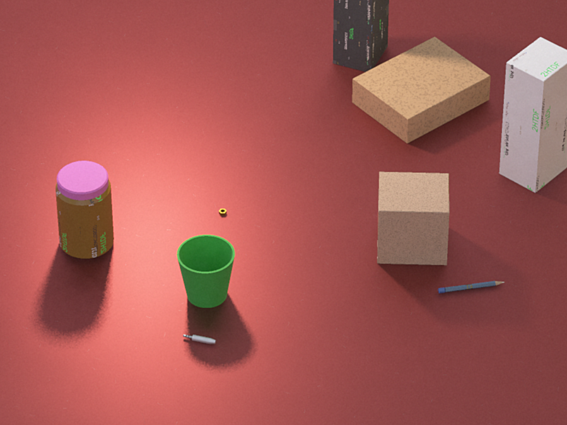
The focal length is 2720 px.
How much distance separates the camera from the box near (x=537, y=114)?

388 cm

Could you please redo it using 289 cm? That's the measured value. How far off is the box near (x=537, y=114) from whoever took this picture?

289 cm

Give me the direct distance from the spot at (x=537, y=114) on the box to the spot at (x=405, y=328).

28 cm

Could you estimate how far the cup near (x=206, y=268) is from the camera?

284 cm

